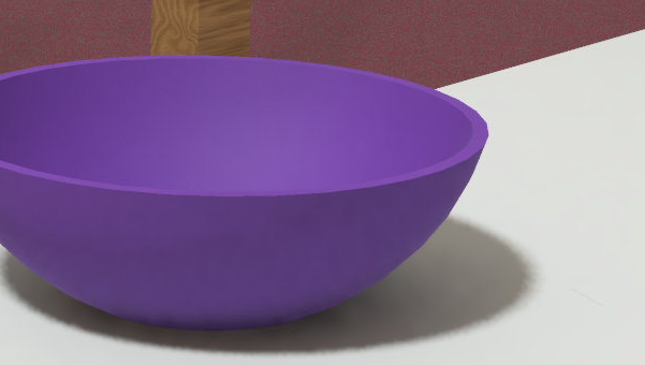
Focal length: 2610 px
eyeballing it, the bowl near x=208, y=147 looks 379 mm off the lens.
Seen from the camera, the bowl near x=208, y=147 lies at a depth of 552 mm.
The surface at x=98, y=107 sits 548 mm from the camera.
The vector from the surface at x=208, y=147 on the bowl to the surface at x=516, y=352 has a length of 97 mm.
